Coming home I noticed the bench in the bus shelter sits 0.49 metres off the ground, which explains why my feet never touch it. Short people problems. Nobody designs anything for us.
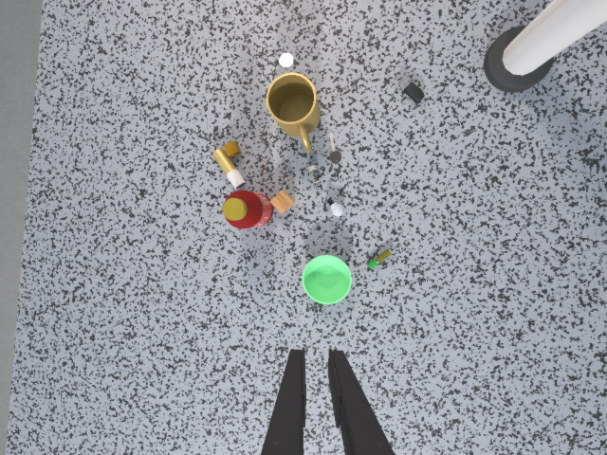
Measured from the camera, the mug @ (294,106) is 0.55 metres away.
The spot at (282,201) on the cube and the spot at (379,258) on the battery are 0.18 metres apart.
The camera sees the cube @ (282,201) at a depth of 0.53 metres.
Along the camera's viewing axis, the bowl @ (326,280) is 0.55 metres out.
